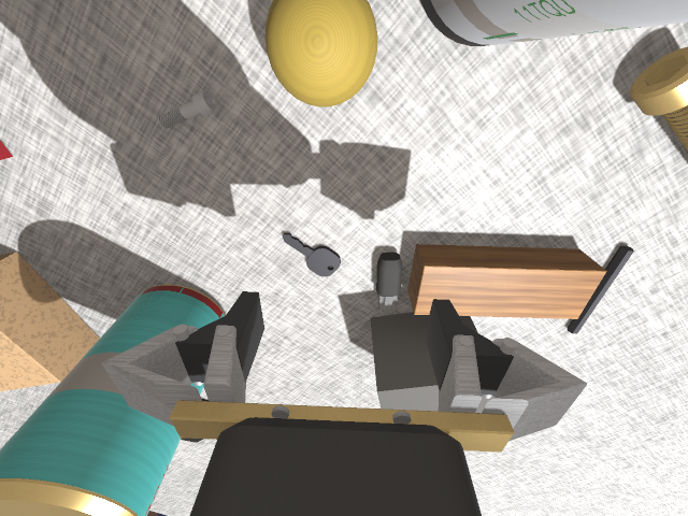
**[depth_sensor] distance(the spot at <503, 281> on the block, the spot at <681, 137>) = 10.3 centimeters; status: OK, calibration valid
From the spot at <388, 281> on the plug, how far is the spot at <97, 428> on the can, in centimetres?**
15.6

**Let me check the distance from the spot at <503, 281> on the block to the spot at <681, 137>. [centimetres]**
10.3

